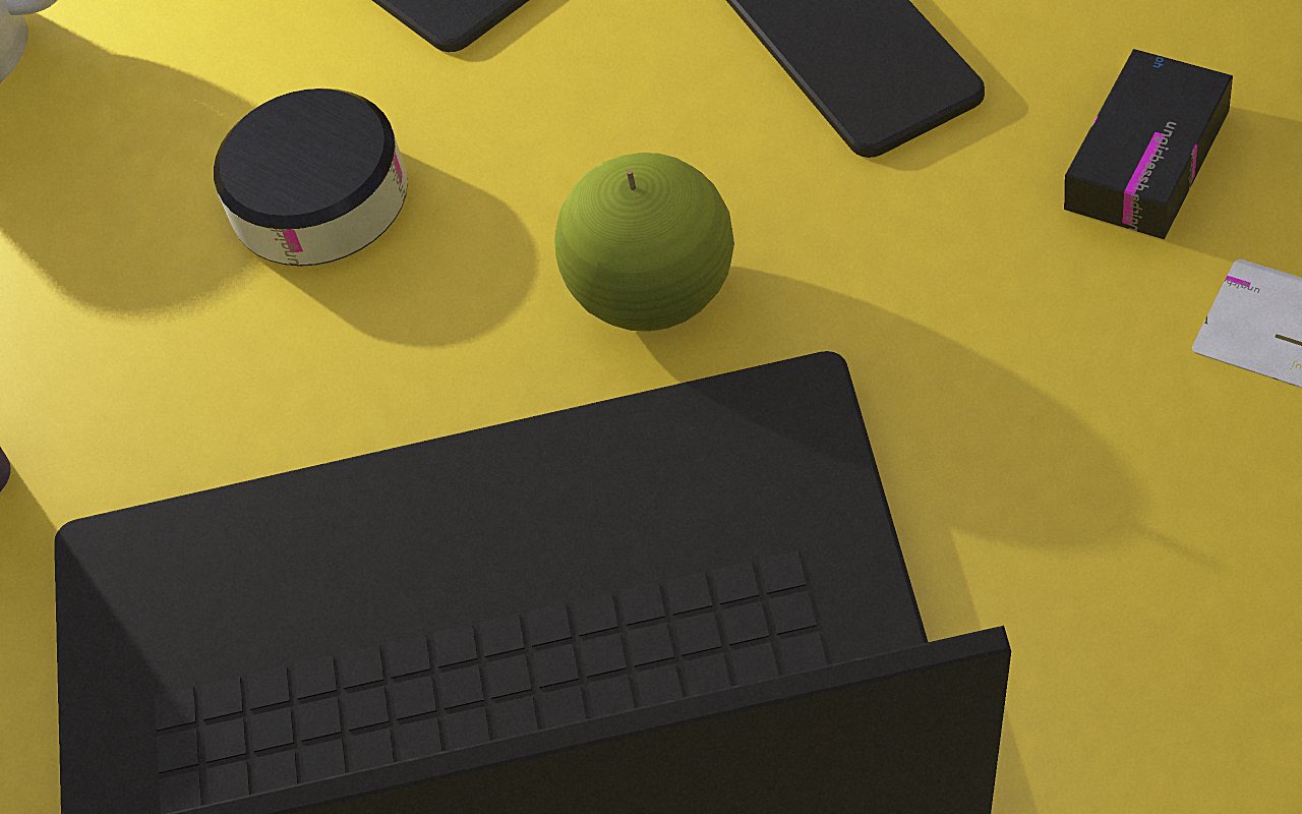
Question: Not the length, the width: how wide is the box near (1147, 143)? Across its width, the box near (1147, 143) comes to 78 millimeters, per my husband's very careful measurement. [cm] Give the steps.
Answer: Real size = 7.8 cm (from the question)
There's nothing to calculate: the width is 7.8 cm.
